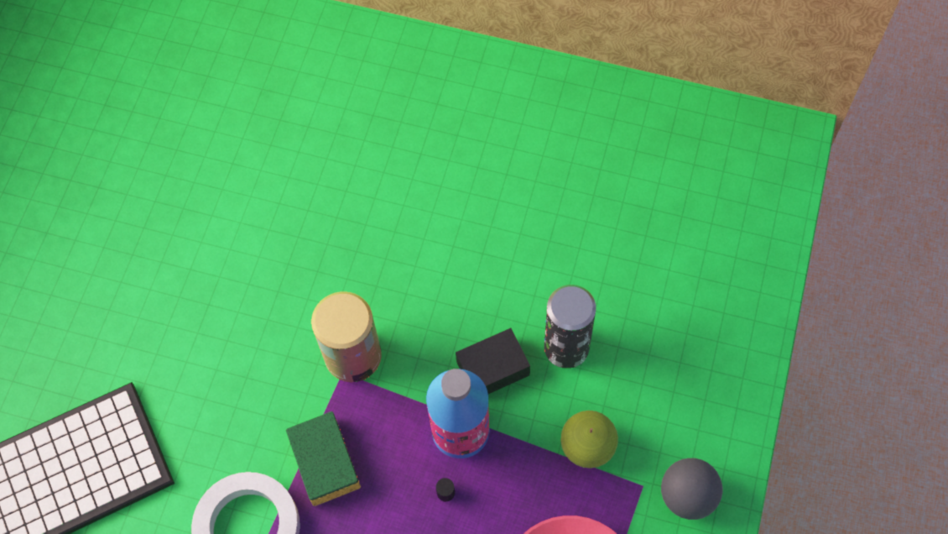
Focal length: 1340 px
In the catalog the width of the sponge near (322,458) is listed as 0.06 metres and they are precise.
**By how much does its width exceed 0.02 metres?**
0.04 metres

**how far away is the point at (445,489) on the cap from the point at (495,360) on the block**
0.17 metres

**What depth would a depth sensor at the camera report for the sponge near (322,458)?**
1.59 metres

